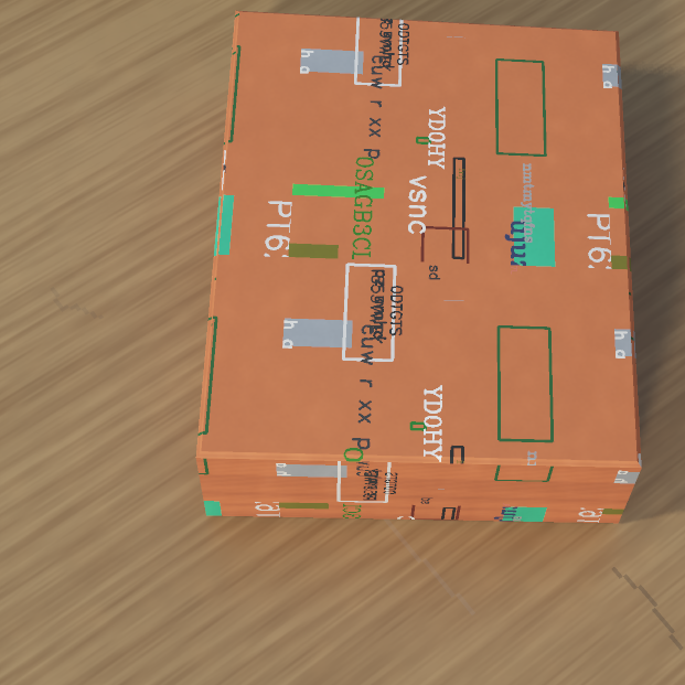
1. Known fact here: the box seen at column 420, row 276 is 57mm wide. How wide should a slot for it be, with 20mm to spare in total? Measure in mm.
77mm
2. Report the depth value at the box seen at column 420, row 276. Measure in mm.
about 228mm
